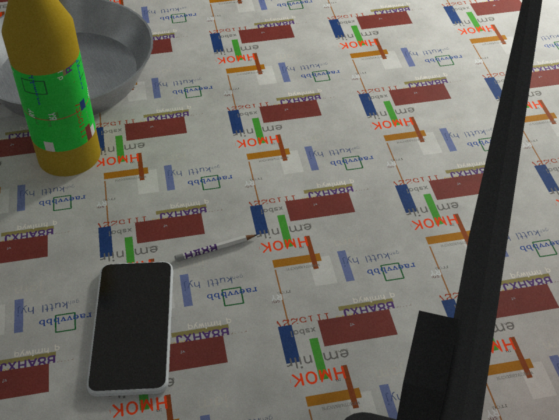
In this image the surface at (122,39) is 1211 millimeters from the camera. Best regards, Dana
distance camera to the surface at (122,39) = 1211 millimeters
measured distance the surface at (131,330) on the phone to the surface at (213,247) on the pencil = 134 millimeters
